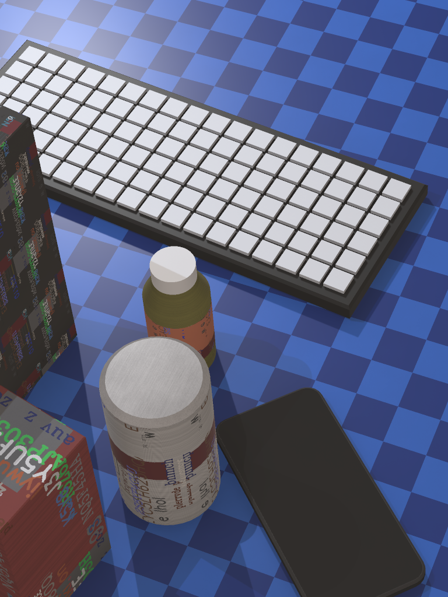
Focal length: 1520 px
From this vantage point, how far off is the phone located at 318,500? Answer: 97.3 centimetres
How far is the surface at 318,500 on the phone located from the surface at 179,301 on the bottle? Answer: 15.6 centimetres
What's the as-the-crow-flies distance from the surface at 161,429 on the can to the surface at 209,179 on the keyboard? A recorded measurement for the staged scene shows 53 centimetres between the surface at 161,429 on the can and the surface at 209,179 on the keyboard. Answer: 53 centimetres
